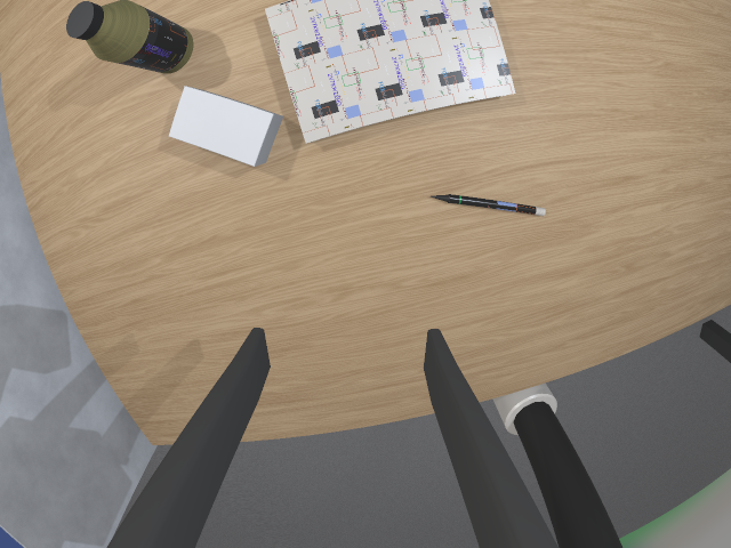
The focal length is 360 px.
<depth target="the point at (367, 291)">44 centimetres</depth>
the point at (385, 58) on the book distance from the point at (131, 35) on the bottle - 24 centimetres
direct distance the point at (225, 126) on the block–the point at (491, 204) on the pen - 30 centimetres
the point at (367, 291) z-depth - 44 centimetres
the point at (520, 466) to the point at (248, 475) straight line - 166 centimetres
